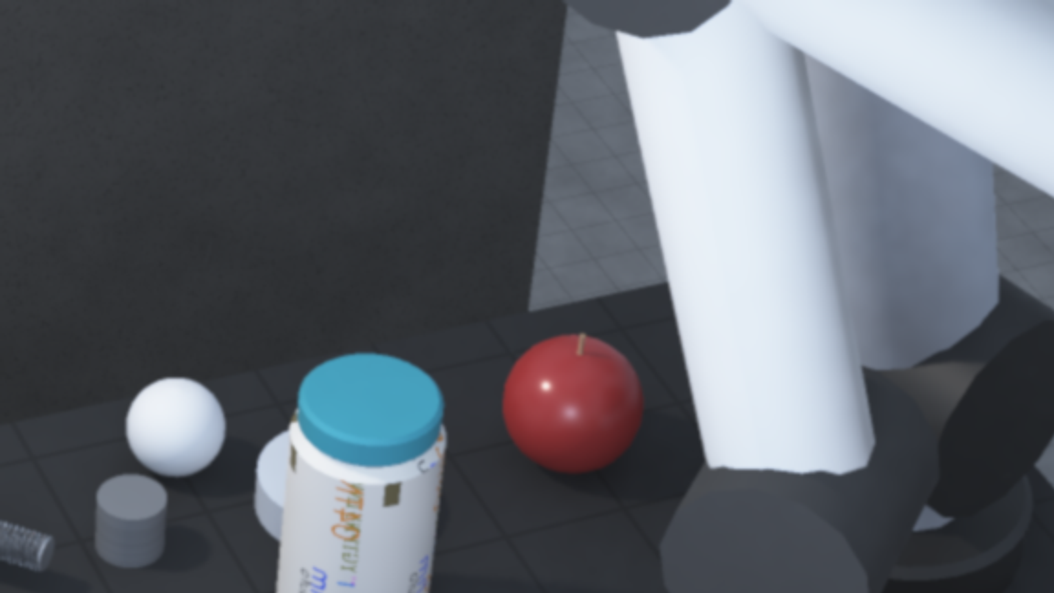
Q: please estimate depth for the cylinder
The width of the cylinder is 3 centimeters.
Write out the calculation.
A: Physical span = 3.0 cm (from the question)
Edges: (97, 520), (165, 520)
Span in the image = 165 - 97 = 68 px
Focal length ≈ 3790 px
Depth = focal length · physical span / span in the image = 3790 · 3.0 / 68 = 167.2 cm
